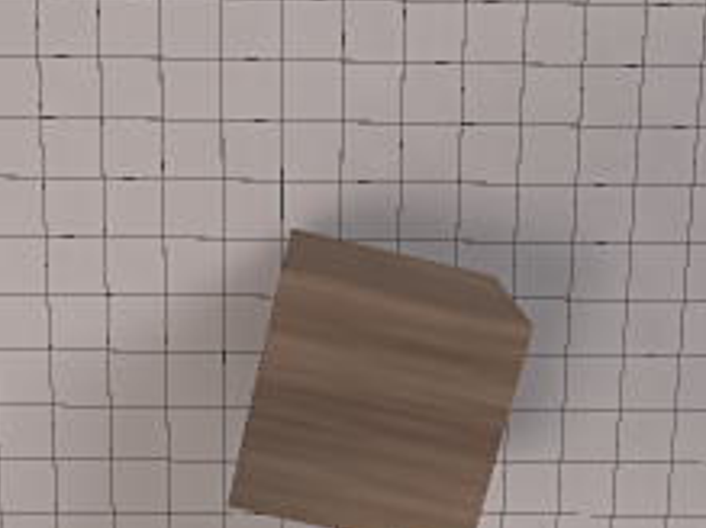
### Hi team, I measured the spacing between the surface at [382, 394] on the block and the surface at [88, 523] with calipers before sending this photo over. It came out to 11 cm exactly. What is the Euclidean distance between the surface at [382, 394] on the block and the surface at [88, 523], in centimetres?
No need to estimate: it's 11 cm.

